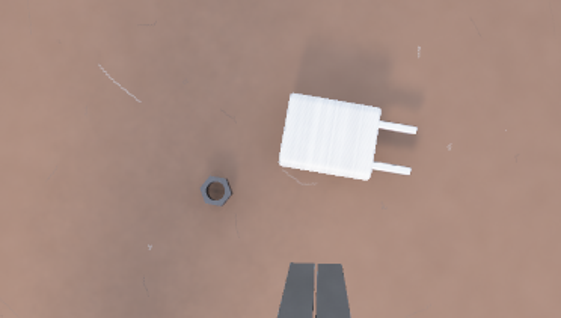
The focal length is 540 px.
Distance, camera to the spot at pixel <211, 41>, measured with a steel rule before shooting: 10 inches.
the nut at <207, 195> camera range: 10 inches
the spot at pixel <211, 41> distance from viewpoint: 10 inches
